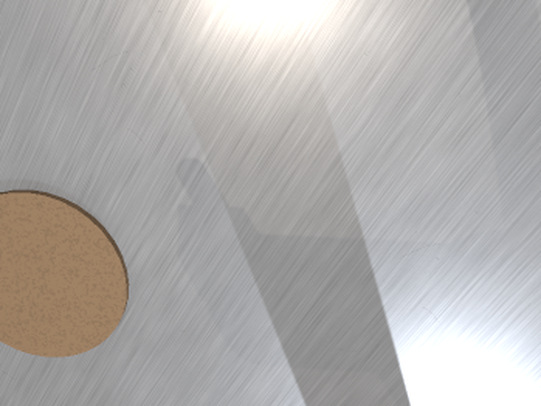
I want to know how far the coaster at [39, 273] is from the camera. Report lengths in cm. I'd say 28.8 centimeters.
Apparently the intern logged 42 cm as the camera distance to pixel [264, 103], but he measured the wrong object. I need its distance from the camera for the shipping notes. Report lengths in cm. Roughly 25.6 centimeters from the viewpoint.
